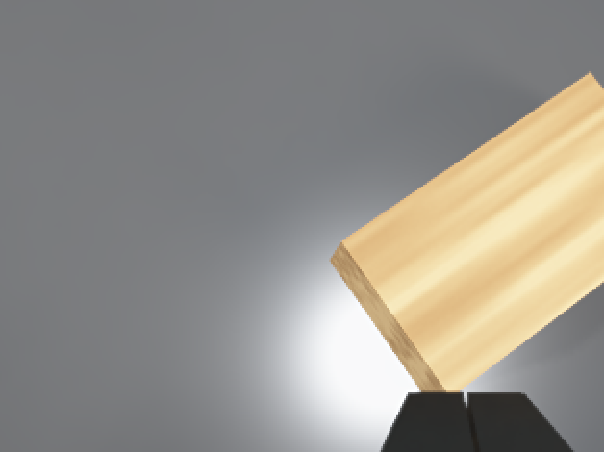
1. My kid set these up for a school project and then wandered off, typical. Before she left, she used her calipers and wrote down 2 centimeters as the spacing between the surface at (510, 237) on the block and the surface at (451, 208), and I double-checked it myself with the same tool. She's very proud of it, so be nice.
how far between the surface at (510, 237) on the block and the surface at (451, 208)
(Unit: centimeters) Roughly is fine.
2 centimeters
